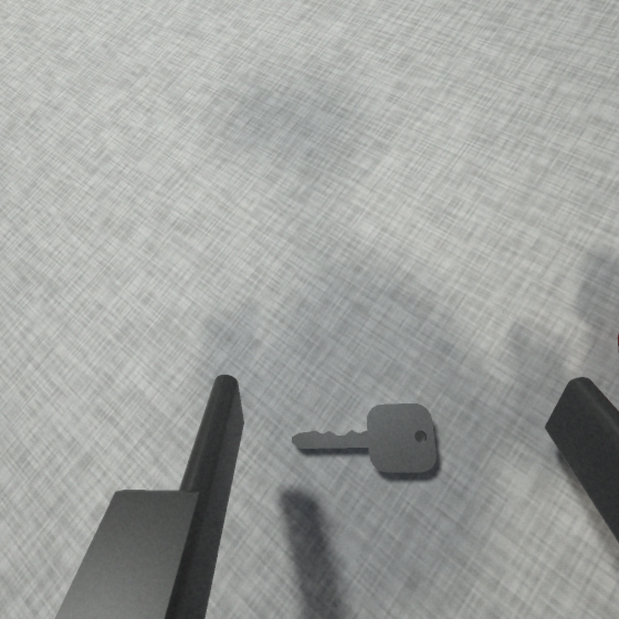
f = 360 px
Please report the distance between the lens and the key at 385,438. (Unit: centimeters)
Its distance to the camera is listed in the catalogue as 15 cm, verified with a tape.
15 cm.
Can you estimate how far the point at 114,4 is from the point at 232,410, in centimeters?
33.9 cm.
